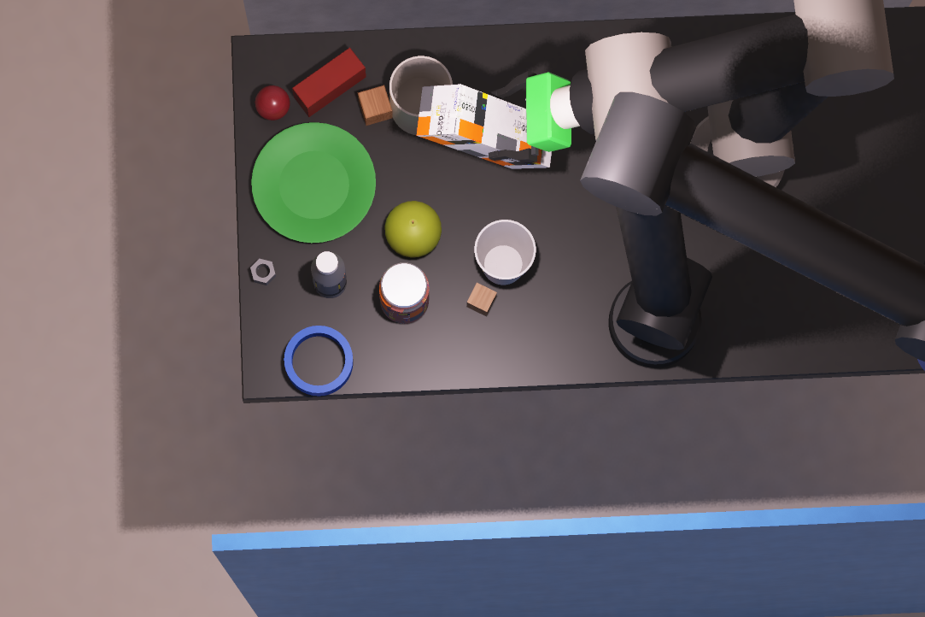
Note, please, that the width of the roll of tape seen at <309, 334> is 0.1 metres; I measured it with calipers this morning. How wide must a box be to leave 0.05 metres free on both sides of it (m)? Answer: 0.2
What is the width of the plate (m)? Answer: 0.19
